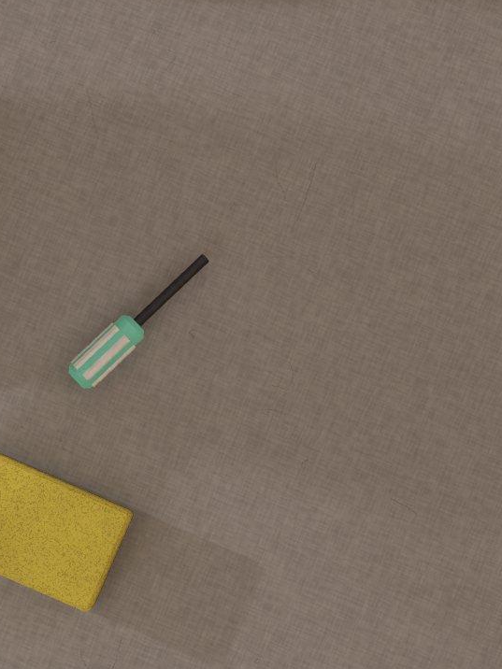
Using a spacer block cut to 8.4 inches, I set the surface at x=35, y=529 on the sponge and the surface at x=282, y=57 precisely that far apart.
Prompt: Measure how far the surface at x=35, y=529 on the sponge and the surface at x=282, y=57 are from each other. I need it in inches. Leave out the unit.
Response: 8.4

